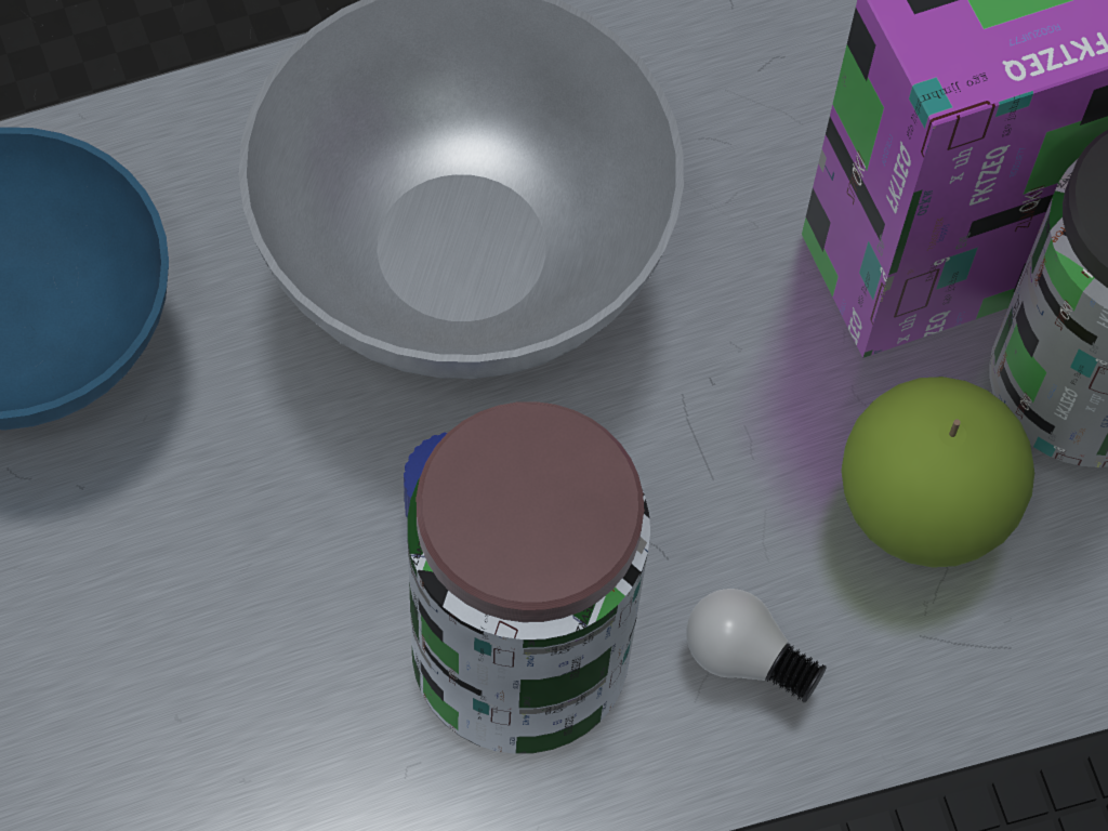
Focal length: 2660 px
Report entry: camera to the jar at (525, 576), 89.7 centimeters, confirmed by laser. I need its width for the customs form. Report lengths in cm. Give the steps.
Depth ≈ 89.7 cm, as given
Edge pixels: (409, 577), (643, 577)
Apparent size = 643 - 409 = 234 px
Actual size = depth × apparent size / focal length = 89.7 × 234 / 2660 = 7.9 cm
